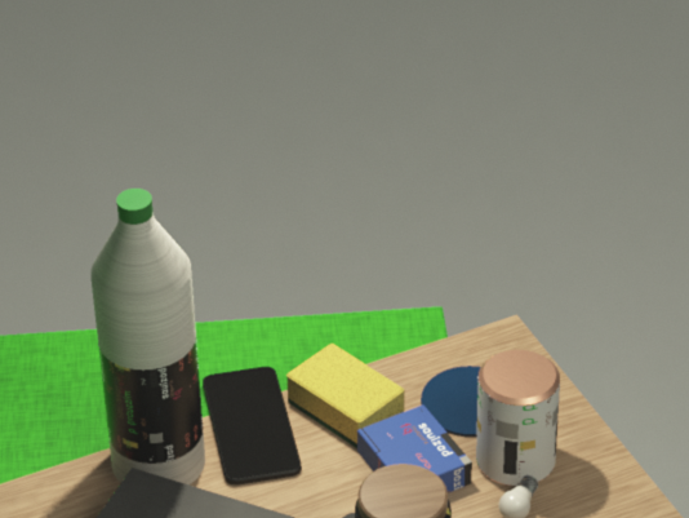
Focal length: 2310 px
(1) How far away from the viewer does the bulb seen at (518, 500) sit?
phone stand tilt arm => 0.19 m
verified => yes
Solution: About 2.08 m
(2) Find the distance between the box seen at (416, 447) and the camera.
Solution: About 2.13 m
